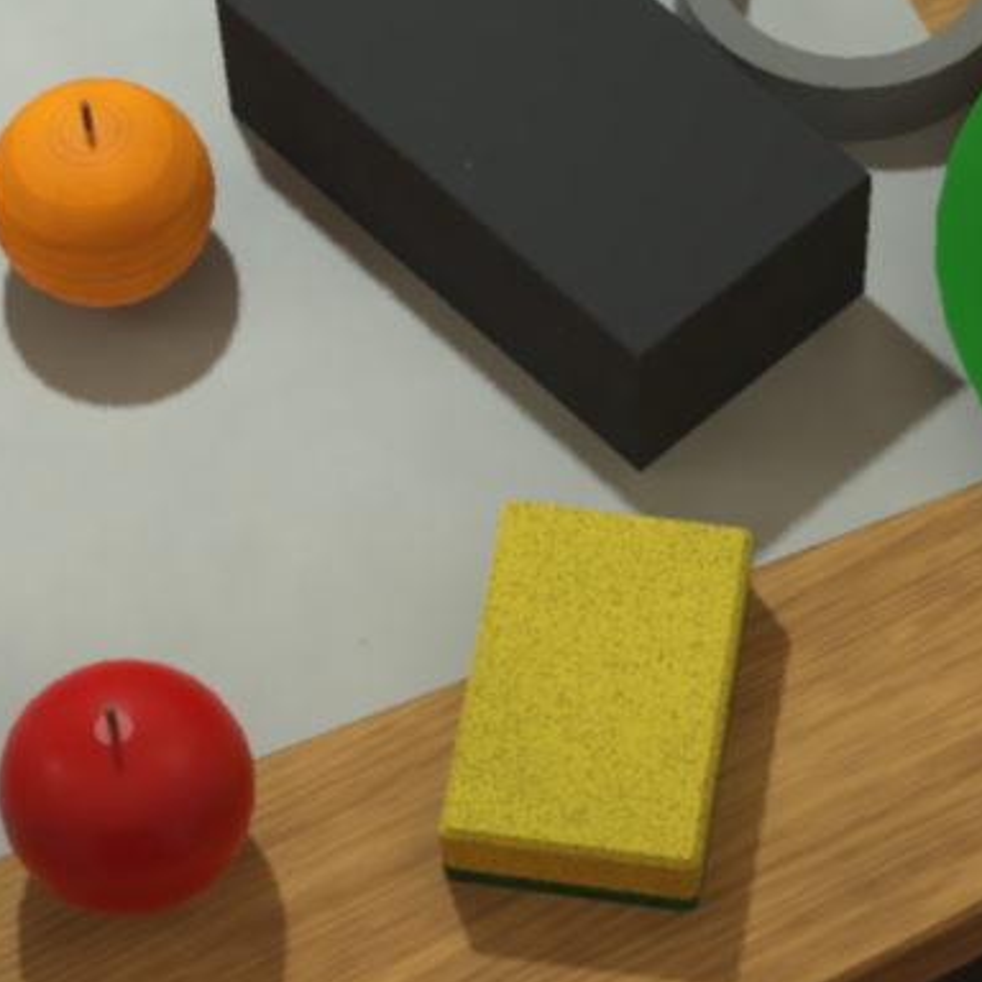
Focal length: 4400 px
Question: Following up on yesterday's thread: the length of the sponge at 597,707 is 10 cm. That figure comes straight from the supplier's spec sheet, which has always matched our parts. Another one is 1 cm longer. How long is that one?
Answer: 11 cm

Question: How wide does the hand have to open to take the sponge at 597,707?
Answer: Roughly 6.5 cm

